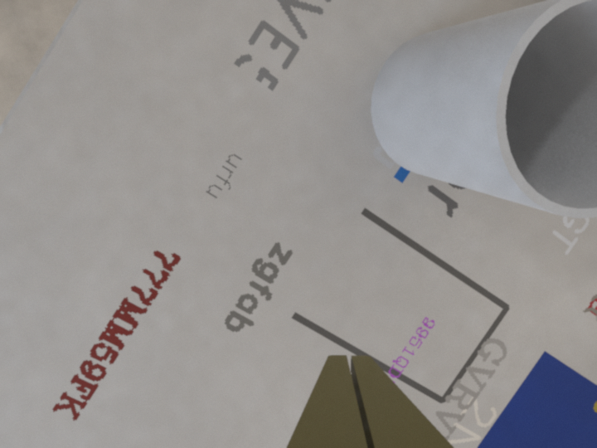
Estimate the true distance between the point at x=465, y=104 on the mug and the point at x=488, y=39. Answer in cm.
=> Estimated: 2.1 centimeters.
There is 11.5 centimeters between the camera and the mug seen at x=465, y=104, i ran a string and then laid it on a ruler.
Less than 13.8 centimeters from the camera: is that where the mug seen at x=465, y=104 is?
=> yes
